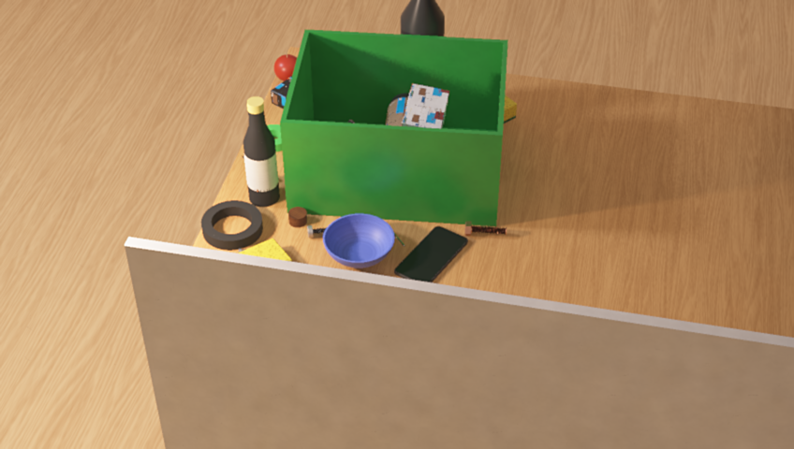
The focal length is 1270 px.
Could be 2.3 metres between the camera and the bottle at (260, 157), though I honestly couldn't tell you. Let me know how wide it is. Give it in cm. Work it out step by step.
Distance ≈ 236.8 cm
Edge pixels: (245, 153), (275, 150)
Span in the image = sqrt((275 - 245)^2 + (153 - 150)^2) = 30 px
True span = distance * span in the image / focal length = 236.8 * 30 / 1270 = 5.6 cm
